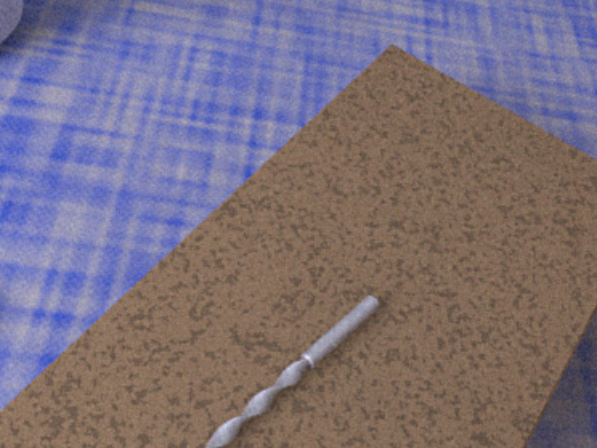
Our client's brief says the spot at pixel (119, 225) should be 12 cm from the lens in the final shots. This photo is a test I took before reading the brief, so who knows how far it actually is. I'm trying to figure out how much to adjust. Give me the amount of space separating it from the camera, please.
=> 26 cm
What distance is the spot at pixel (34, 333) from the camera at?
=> 23.4 cm
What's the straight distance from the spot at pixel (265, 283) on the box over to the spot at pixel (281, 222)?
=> 2 cm
